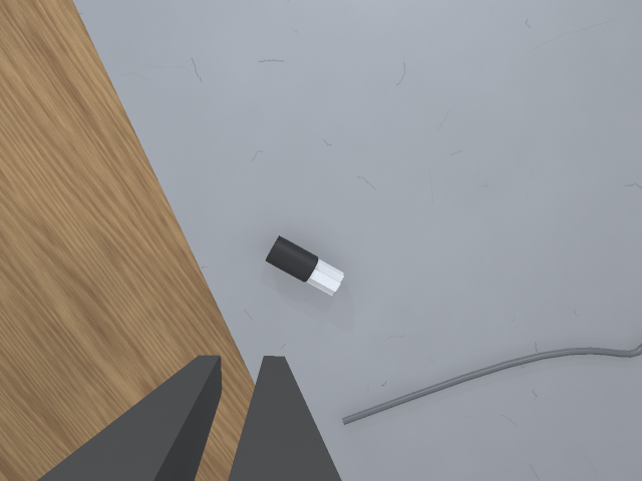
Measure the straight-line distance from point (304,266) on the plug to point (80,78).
13.6 centimetres
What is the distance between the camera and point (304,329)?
24.3 centimetres
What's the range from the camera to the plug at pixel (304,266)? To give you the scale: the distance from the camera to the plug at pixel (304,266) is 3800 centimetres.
About 22.1 centimetres, going by the photo. Is 3800 centimetres a typo?
